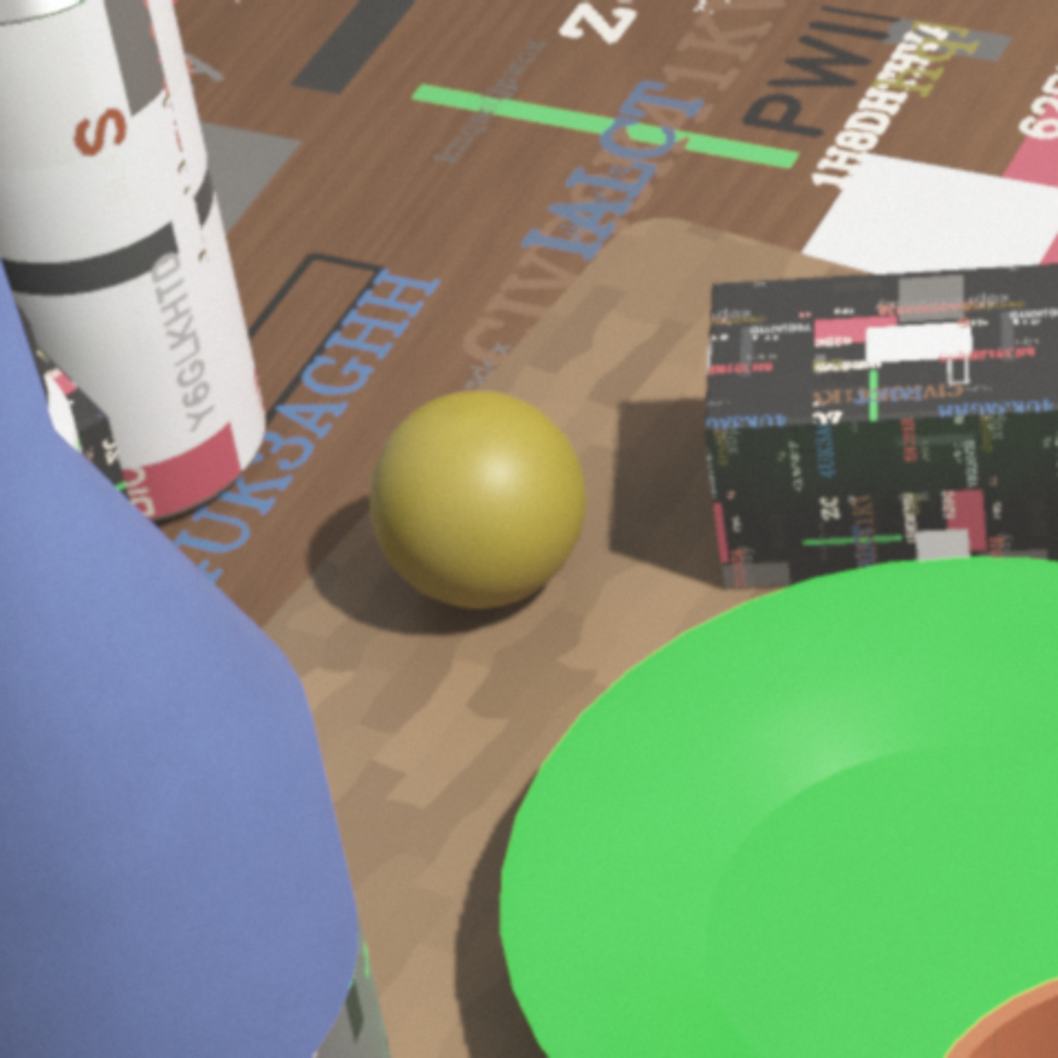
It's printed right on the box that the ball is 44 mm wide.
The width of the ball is 44 mm.
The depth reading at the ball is 814 mm.
